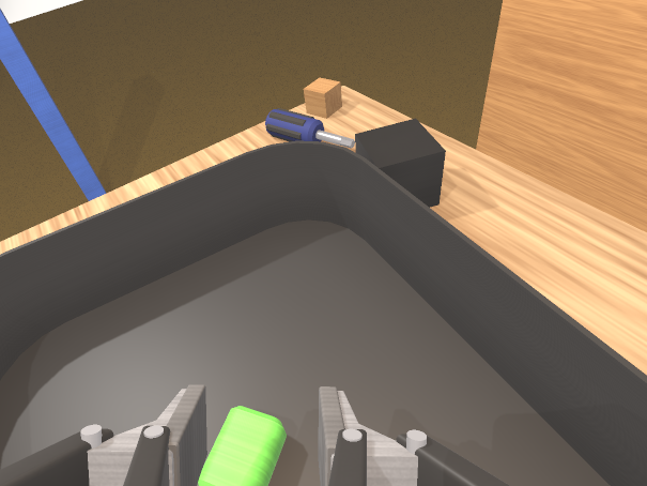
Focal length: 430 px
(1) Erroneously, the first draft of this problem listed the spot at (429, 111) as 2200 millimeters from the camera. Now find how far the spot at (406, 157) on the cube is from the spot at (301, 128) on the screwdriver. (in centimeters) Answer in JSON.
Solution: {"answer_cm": 12}
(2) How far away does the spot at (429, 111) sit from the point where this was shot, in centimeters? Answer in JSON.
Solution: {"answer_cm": 164.5}
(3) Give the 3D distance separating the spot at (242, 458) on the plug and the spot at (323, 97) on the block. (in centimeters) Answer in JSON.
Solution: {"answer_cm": 31.5}
